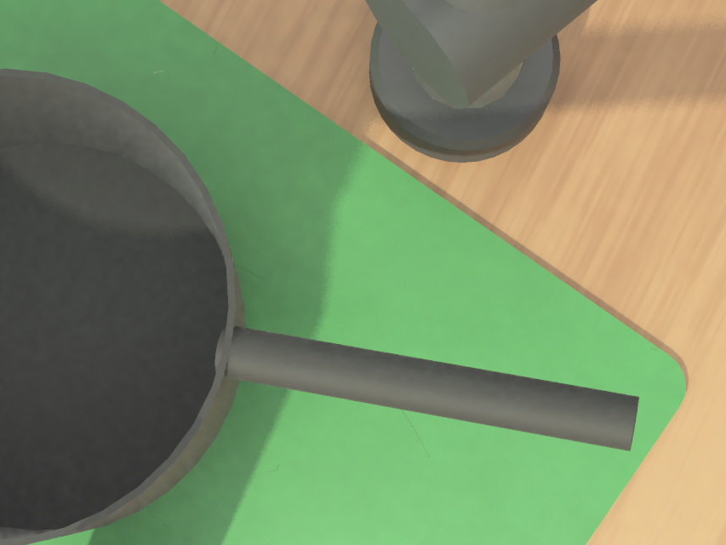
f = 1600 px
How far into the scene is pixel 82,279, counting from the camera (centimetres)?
77.6 centimetres, roughly.

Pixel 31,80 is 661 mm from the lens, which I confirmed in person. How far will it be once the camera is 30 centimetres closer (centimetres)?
It works out to 36.1 centimetres.

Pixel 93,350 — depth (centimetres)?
The depth is 74.9 centimetres.

